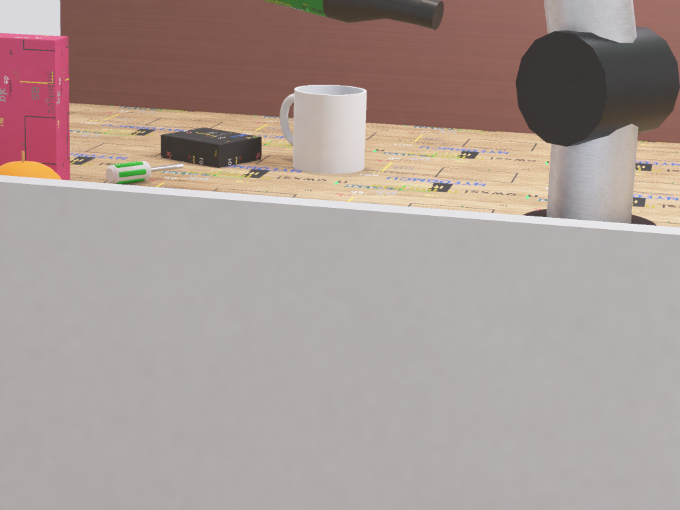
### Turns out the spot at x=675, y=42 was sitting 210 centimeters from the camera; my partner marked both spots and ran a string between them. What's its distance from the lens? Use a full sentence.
Along the camera's viewing axis, the spot at x=675, y=42 is 210 centimeters out.

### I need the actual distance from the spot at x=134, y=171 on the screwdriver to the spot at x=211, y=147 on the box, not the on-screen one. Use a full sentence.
Measured point to point, the spot at x=134, y=171 on the screwdriver and the spot at x=211, y=147 on the box are 14 centimeters apart.

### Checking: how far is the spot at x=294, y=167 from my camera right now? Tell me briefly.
The scene depth at the spot at x=294, y=167 is 187.4 centimeters.

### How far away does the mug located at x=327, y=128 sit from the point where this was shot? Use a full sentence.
The z-distance from the camera to the mug located at x=327, y=128 is 183.5 centimeters.

